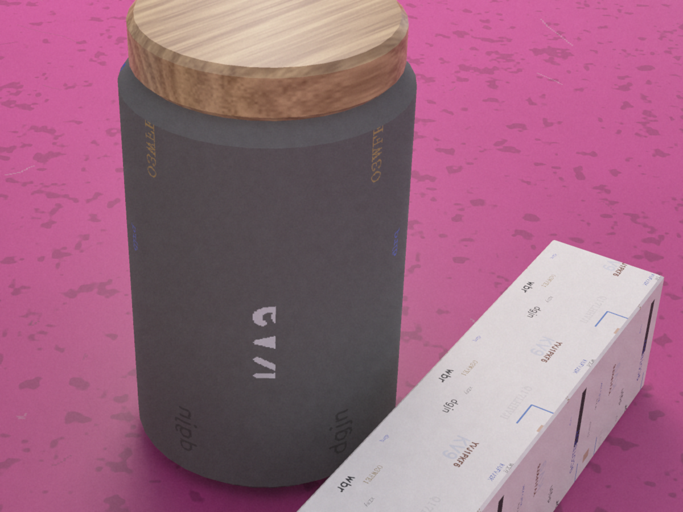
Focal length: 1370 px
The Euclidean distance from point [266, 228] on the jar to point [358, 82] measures 1.8 inches.
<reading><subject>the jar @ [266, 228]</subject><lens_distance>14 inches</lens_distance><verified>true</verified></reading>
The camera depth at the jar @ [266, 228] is 14 inches.
